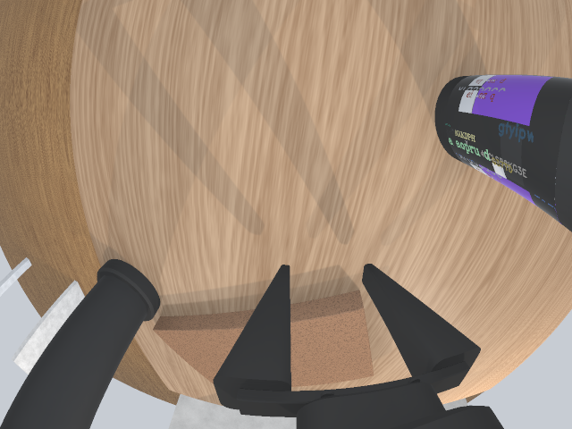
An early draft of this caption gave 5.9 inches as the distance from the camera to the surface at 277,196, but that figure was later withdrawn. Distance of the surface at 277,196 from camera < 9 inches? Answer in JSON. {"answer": true}
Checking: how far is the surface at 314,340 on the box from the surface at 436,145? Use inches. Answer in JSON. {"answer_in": 8.2}
